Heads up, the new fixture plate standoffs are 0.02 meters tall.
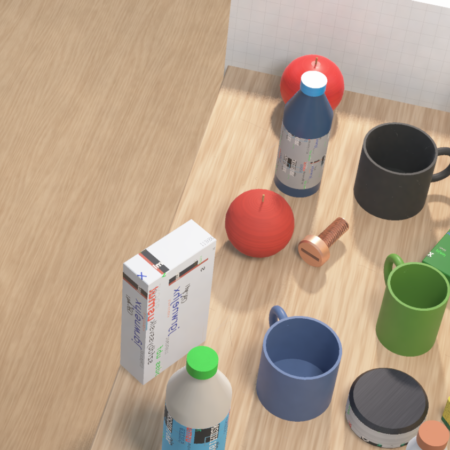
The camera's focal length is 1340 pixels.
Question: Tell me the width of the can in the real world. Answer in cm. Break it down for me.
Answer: Depth ≈ 140.2 cm
Edges: (347, 398), (425, 417)
Size in the image = sqrt((425 - 347)^2 + (417 - 398)^2) = 80 px
Real size = depth * size in the image / focal length = 140.2 * 80 / 1340 = 8.4 cm
